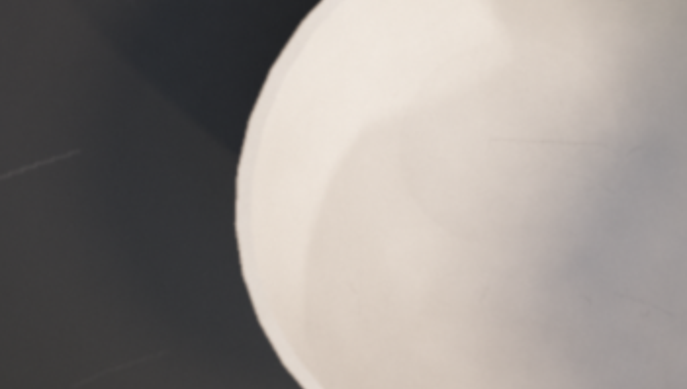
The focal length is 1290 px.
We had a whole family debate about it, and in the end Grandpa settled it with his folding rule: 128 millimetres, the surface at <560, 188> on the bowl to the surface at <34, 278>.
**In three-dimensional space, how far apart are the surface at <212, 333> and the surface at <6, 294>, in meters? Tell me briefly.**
It comes to 0.052 meters.

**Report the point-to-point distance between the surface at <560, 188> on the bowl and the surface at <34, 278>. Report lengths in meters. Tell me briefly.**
Straight line: 0.128 meters.

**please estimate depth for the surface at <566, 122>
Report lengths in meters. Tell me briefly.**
The depth is 0.31 meters.

